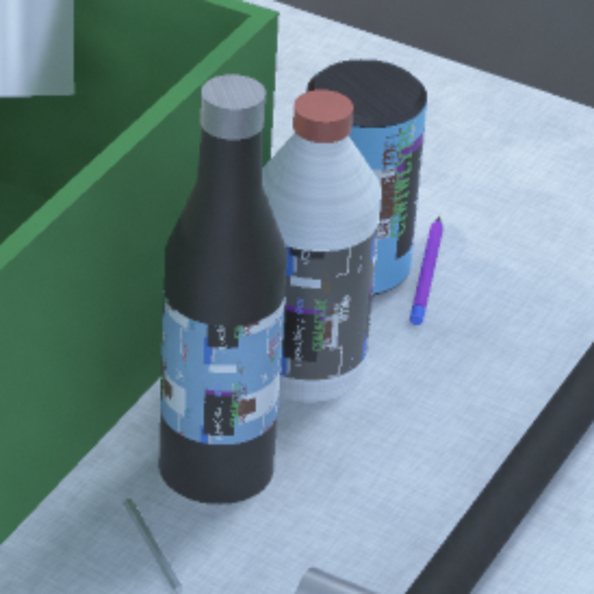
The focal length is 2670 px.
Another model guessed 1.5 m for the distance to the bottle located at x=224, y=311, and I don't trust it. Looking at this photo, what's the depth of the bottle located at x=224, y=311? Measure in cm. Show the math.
Actual size ≈ 5.8 cm
Edges: (166, 287), (285, 293)
Size in the image = sqrt((285 - 166)^2 + (293 - 287)^2) = 119 px
Distance = focal length * actual size / size in the image = 2670 * 5.8 / 119 = 130.1 cm
